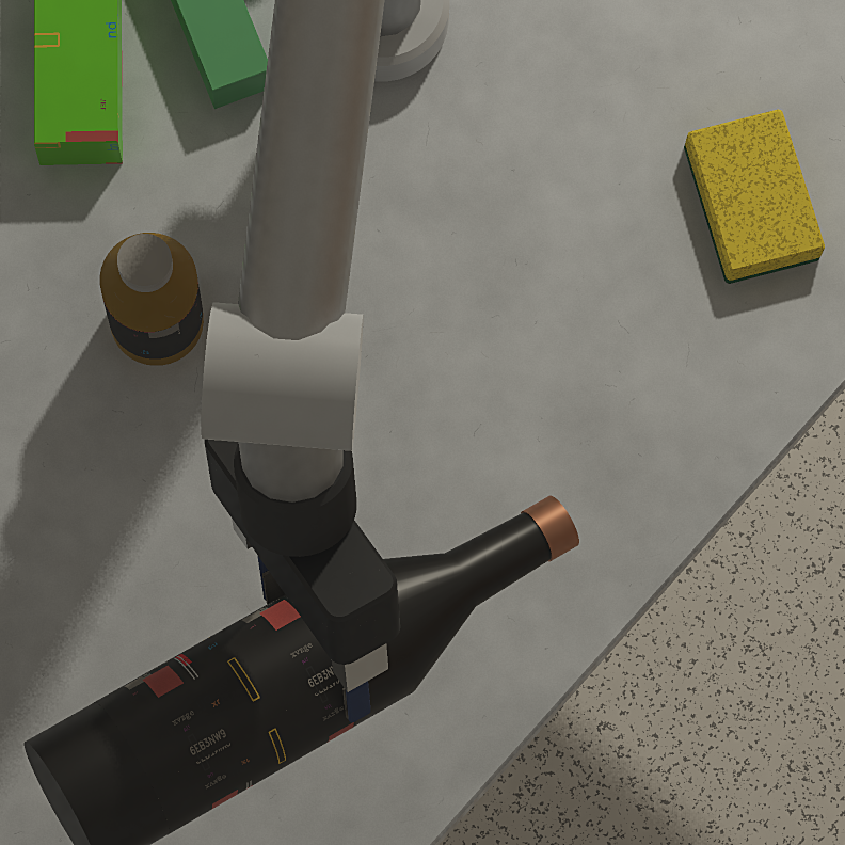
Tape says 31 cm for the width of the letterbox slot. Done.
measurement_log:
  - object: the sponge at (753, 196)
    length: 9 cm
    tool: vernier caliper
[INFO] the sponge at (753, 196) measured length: 9 cm
